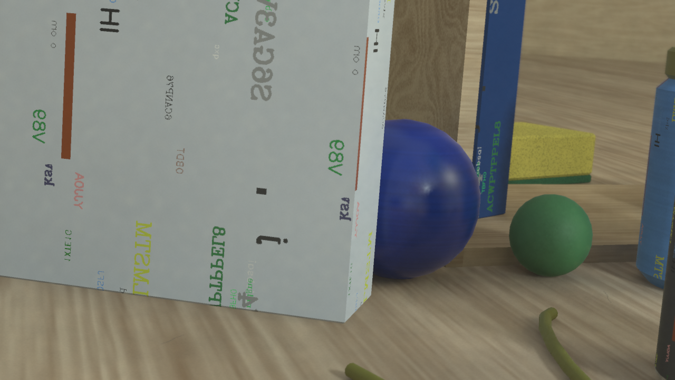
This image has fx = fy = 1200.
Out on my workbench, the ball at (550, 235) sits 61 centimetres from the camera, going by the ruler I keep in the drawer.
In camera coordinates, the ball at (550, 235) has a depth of 61 centimetres.
